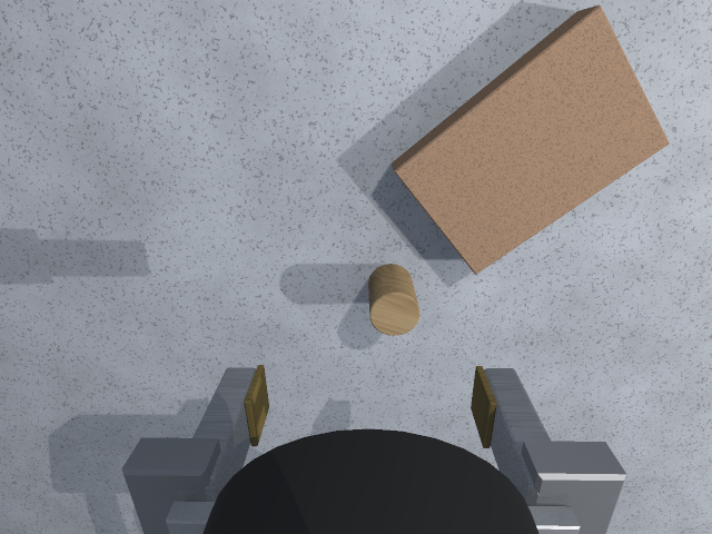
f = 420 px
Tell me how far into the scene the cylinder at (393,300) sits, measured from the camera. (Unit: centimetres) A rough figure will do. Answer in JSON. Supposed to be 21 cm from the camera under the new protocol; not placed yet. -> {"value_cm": 22}
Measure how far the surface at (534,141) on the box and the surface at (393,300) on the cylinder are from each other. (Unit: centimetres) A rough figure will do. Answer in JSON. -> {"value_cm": 10}
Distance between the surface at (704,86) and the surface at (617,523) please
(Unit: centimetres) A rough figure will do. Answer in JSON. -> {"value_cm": 35}
